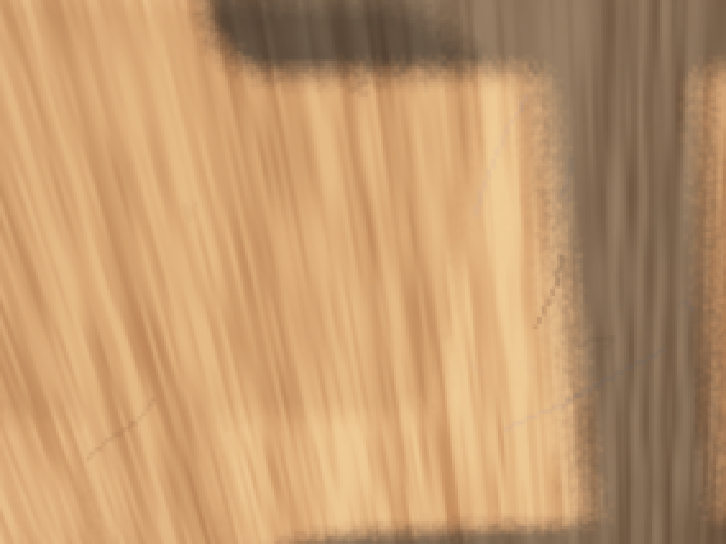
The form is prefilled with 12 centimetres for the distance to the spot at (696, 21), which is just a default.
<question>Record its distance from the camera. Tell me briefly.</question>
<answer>Approximately 10 centimetres.</answer>
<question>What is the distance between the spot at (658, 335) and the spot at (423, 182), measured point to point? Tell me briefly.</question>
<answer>Close to 4 centimetres.</answer>
